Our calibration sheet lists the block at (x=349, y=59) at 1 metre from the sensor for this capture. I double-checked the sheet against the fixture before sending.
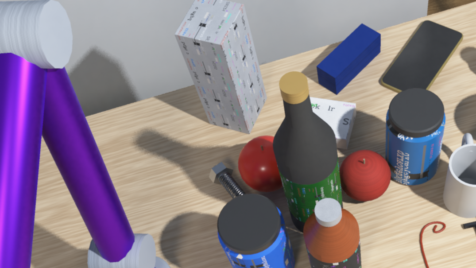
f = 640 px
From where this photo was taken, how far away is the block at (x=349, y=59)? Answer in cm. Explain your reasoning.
Depth = 100.0 cm (given)
So the depth is 100.0 cm.
